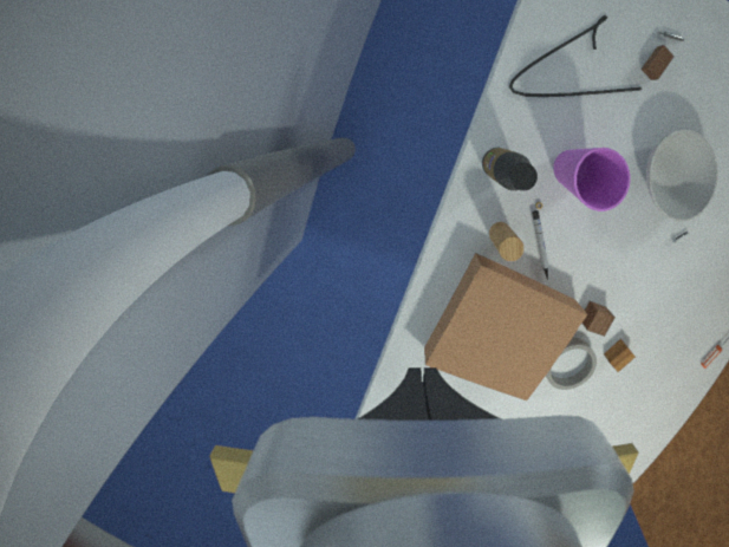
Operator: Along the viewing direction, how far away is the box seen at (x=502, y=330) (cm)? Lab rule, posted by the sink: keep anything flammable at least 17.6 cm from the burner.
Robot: 53.4 cm
